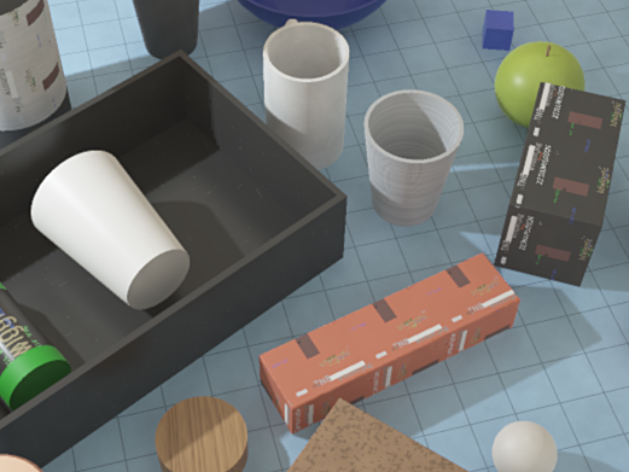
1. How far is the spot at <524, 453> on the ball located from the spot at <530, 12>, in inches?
~18.8 in
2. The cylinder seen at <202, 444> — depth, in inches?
~29.1 in
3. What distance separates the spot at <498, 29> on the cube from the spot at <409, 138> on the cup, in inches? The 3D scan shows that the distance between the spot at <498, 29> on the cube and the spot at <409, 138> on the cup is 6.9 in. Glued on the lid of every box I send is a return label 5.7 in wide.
6.9 in
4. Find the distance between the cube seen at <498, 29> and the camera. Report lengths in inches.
~39.1 in
